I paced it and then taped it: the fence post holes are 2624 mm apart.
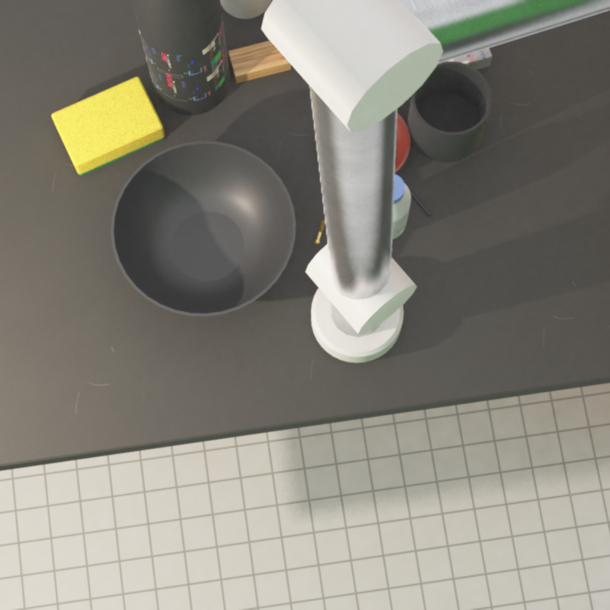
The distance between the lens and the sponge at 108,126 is 1604 mm.
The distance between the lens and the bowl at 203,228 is 1604 mm.
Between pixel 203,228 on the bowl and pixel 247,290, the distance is 96 mm.
